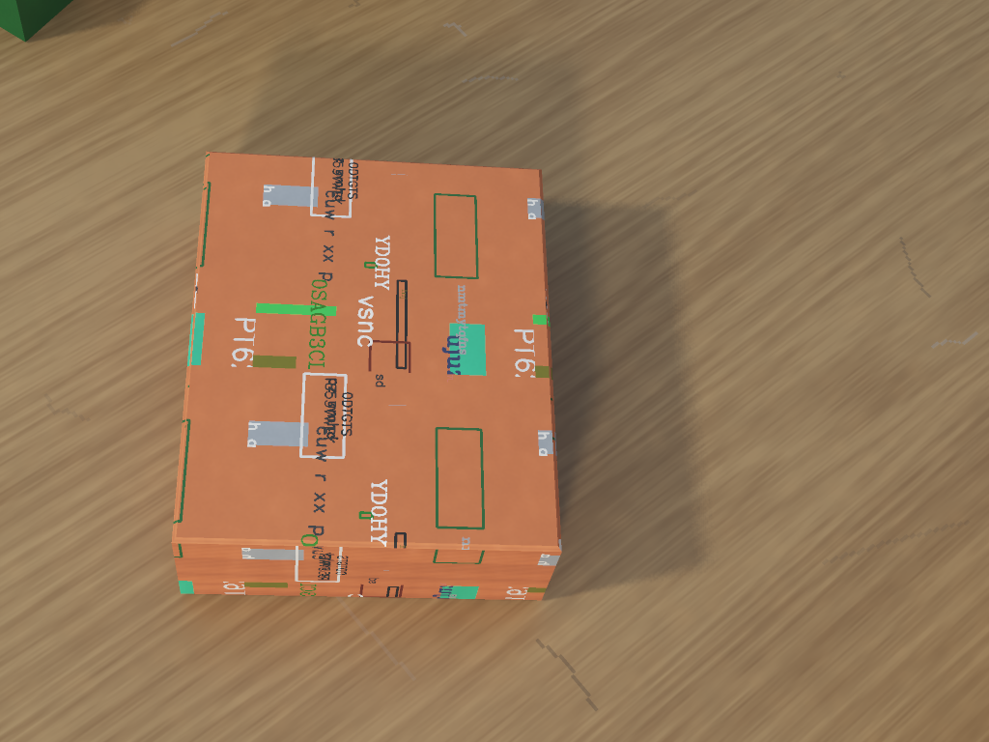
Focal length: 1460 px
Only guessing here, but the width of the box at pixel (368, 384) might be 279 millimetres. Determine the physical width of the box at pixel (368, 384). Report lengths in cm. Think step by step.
Depth ≈ 27.9 cm
Endpoints: (186, 372), (551, 379)
Span in pixels = √((551 - 186)² + (379 - 372)²) = 365 px
Physical span = depth × span in pixels / focal length = 27.9 × 365 / 1460 = 7.0 cm
